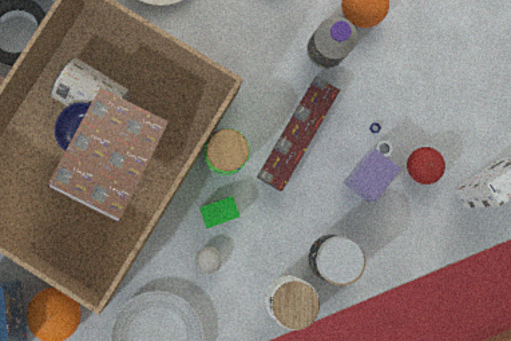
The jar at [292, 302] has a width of 0.08 m.
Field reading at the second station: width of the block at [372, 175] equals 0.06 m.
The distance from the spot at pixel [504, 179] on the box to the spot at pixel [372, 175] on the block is 0.22 m.
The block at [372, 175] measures 0.06 m across.
